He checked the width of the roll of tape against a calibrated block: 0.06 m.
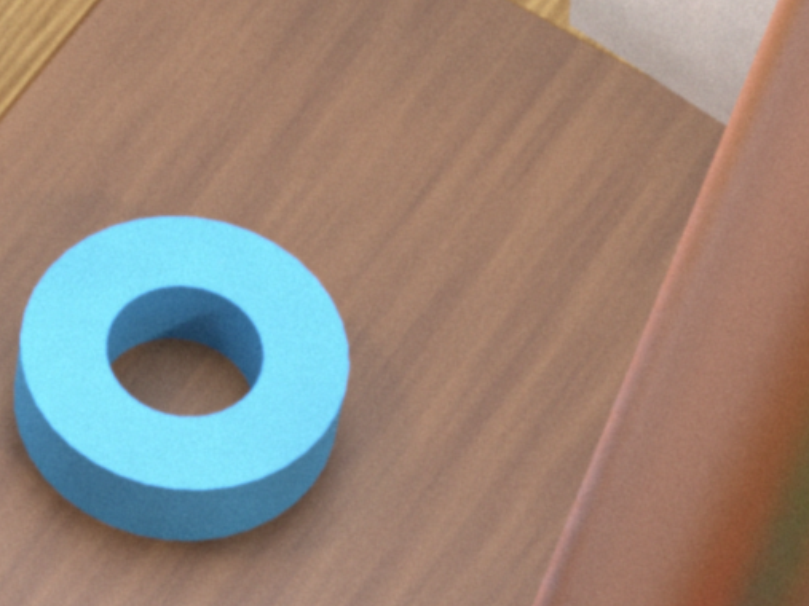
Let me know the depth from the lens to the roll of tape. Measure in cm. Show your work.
Real span ≈ 6.0 cm (as stated)
Opposite edges: (19, 350), (340, 406)
Span in the image = sqrt((340 - 19)^2 + (406 - 350)^2) = 326 px
Focal length ≈ 5830 px
Depth = focal length * real span / span in the image = 5830 * 6.0 / 326 = 107.3 cm
